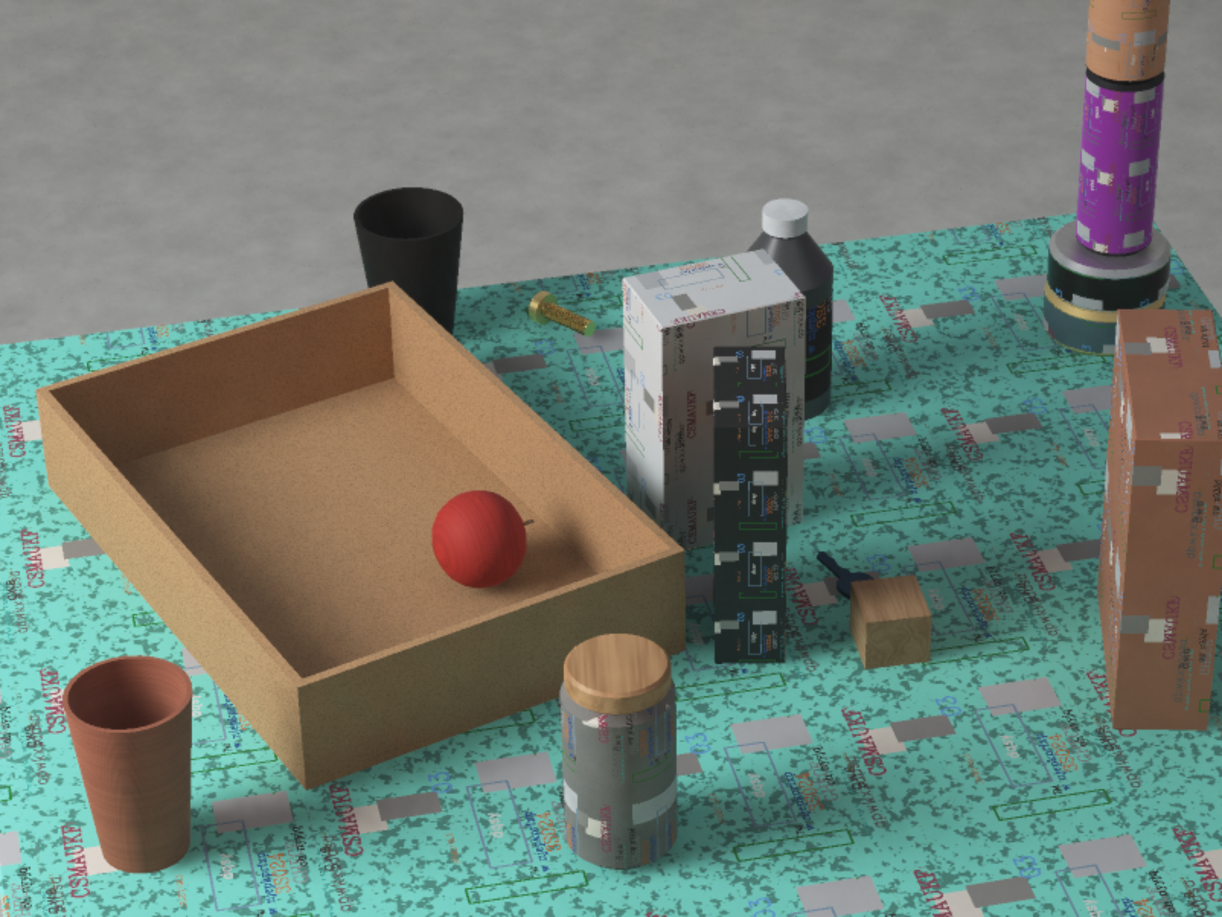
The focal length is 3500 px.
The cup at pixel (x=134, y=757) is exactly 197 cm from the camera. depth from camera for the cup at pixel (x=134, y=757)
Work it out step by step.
Depth = 197.0 cm, as given
No estimate is needed, so the answer is 197.0 cm.
